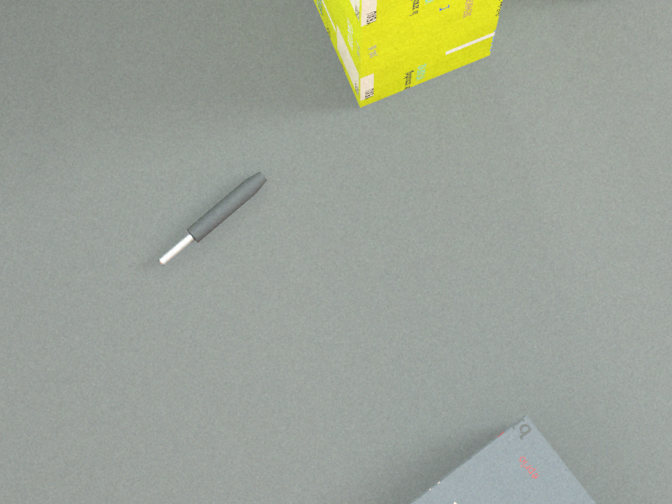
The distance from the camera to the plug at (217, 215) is 808 millimetres.
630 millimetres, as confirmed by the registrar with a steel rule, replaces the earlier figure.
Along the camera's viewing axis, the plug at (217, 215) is 630 millimetres out.
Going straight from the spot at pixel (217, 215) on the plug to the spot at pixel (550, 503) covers 145 millimetres.
